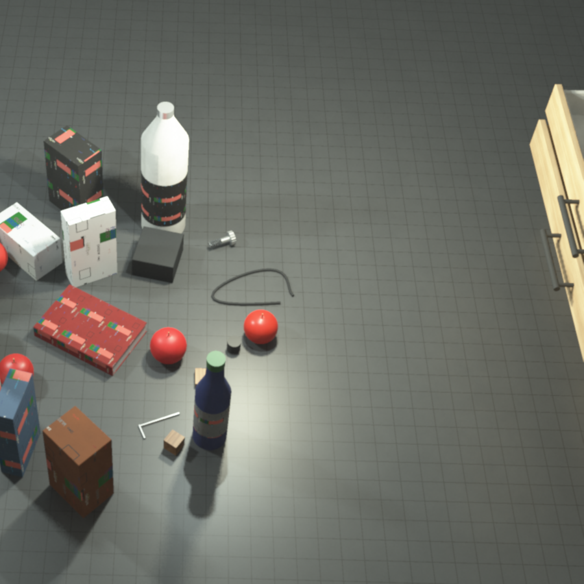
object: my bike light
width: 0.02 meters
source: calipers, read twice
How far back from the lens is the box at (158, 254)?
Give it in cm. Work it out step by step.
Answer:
Physical span: about 8.7 cm
Edges: (135, 250), (179, 258)
Span in pixels = sqrt((179 - 135)^2 + (258 - 250)^2) = 45 px
Focal length: about 1130 px
Depth = focal length * physical span / span in pixels = 1130 * 8.7 / 45 = 218.5 cm
